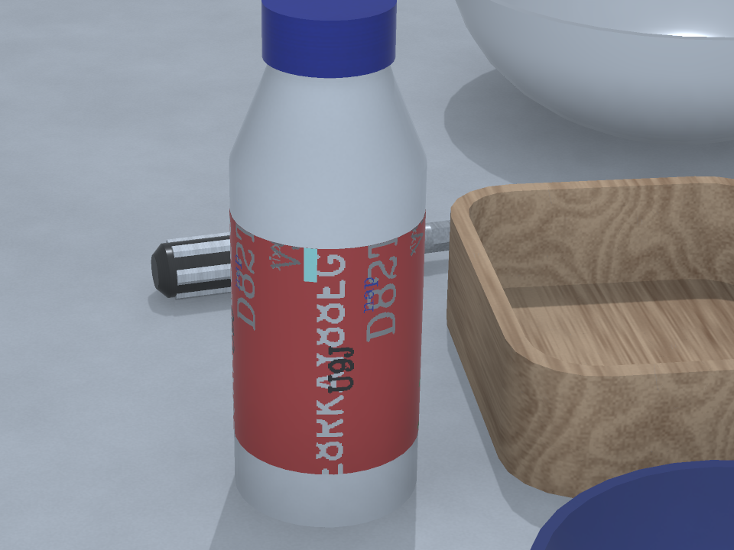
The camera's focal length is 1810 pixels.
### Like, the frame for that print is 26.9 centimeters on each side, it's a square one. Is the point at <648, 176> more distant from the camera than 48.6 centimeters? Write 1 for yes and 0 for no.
1

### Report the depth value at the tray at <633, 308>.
53.5 centimeters

